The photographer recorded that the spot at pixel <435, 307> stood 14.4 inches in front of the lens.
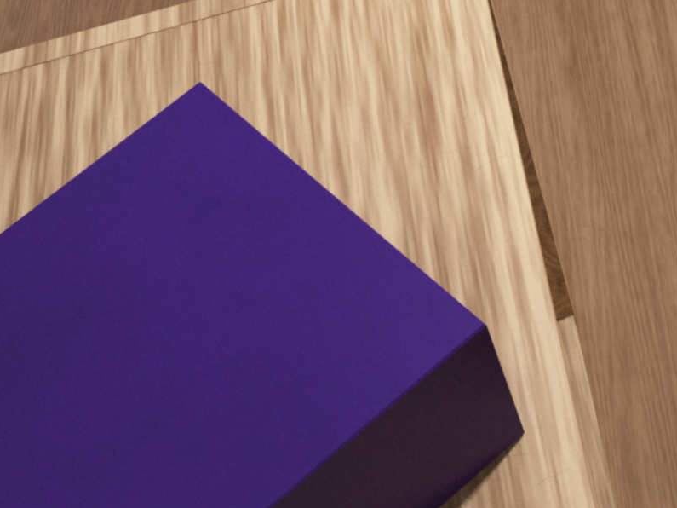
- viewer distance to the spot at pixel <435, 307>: 14.4 inches
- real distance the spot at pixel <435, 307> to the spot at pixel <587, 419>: 13.3 inches
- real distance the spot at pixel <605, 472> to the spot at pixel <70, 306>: 13.5 inches
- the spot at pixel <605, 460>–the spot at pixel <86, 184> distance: 13.1 inches
